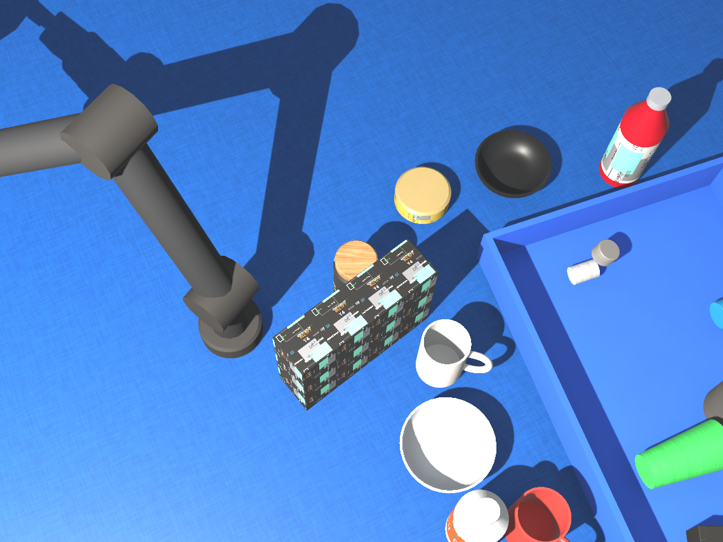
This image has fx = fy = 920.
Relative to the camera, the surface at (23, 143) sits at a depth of 0.98m.
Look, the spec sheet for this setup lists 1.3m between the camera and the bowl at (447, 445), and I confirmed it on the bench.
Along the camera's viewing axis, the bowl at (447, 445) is 1.3m out.
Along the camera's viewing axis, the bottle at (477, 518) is 1.11m out.
